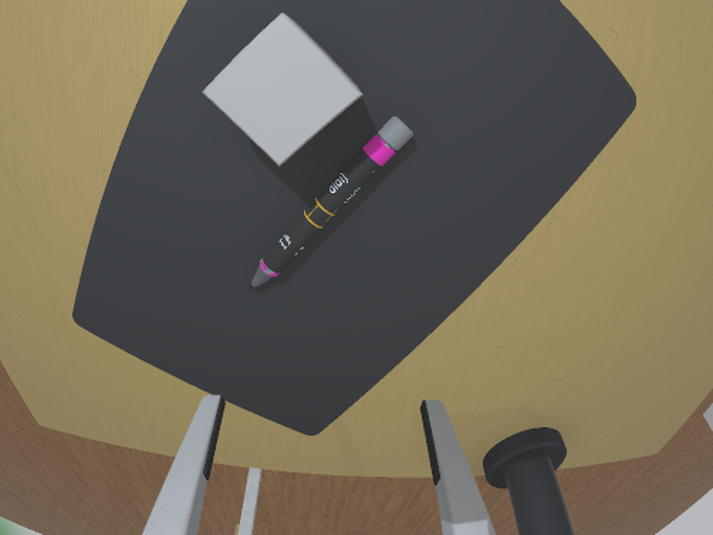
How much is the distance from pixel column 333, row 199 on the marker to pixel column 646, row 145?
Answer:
approximately 8 inches
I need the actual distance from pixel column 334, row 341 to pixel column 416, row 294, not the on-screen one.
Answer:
approximately 2.6 inches
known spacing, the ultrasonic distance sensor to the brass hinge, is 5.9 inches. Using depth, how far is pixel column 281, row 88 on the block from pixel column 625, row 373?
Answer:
approximately 14.5 inches
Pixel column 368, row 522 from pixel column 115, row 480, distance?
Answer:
approximately 61.9 inches
